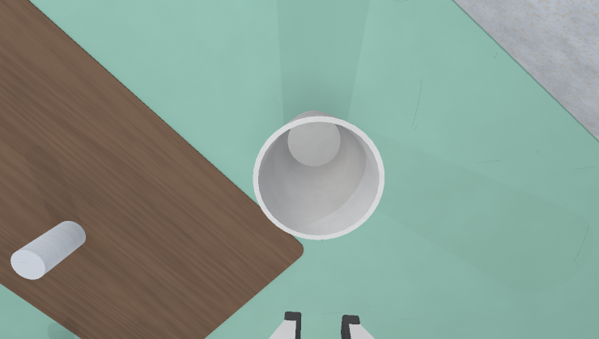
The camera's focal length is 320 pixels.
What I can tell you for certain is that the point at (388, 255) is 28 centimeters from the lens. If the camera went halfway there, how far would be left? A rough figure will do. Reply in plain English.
Going by the figure you gave, it's 14 centimeters.
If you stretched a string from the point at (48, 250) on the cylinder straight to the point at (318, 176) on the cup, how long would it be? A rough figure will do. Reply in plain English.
The vector from the point at (48, 250) on the cylinder to the point at (318, 176) on the cup has a length of 21 centimeters.
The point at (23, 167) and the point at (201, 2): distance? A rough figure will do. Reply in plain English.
A straight line from the point at (23, 167) to the point at (201, 2) would be 20 centimeters long.
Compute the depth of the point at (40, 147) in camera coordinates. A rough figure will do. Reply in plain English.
The point at (40, 147) has a depth from the camera of 26 centimeters.
